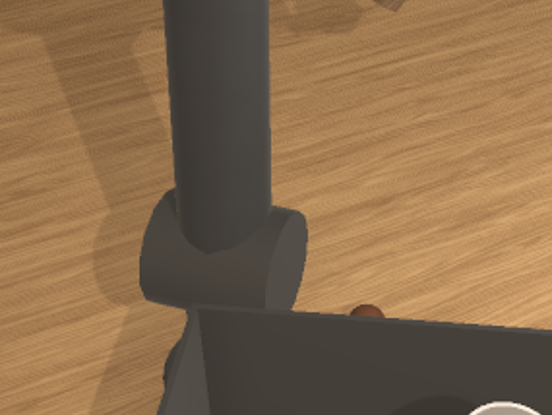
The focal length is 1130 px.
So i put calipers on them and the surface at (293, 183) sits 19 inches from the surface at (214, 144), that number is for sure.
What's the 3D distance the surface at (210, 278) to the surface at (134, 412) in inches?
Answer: It comes to 8.7 inches.
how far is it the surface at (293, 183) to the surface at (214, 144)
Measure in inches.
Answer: Straight line: 19 inches.
